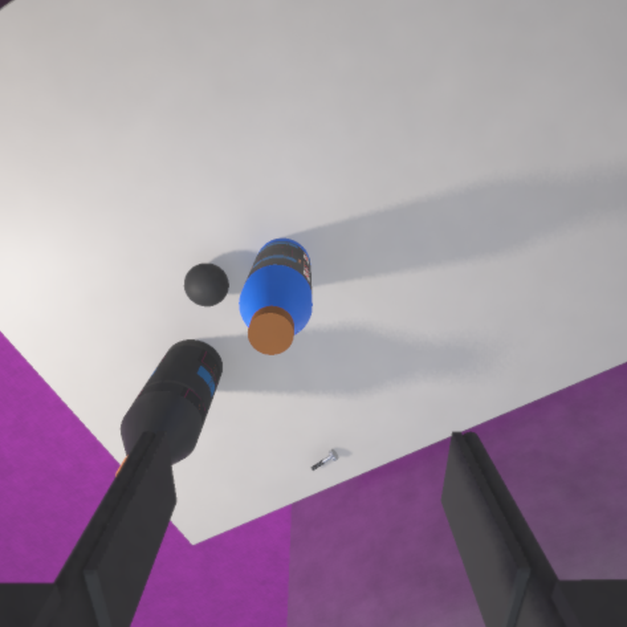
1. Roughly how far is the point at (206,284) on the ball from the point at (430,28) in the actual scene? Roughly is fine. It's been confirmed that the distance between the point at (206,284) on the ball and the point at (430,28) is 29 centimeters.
29 centimeters.
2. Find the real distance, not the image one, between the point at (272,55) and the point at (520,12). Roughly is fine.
21 centimeters.
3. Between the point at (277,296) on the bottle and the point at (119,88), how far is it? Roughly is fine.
24 centimeters.
